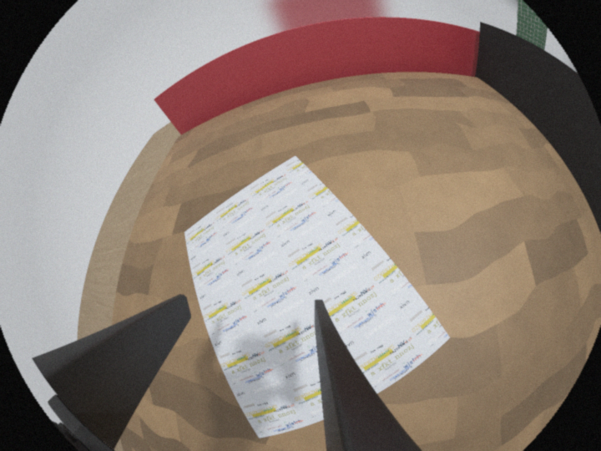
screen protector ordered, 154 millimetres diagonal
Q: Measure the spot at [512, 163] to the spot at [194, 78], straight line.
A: About 741 millimetres.
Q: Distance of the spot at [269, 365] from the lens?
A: About 154 millimetres.
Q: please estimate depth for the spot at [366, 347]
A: About 141 millimetres.
